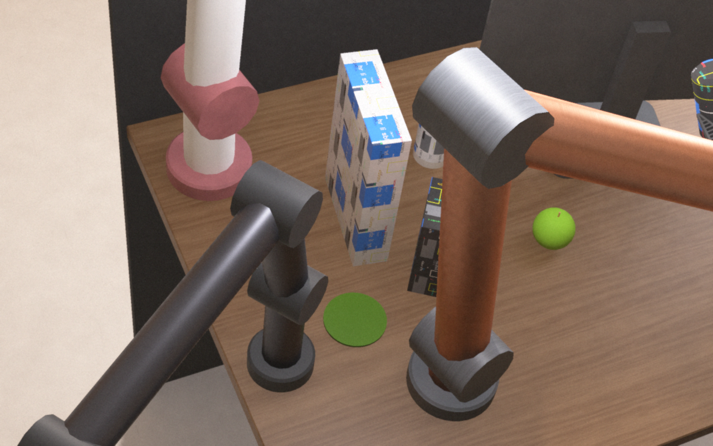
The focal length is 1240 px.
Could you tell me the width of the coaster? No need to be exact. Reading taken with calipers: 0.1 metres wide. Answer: 0.1 metres
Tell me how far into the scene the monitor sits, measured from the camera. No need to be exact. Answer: approx. 2 metres
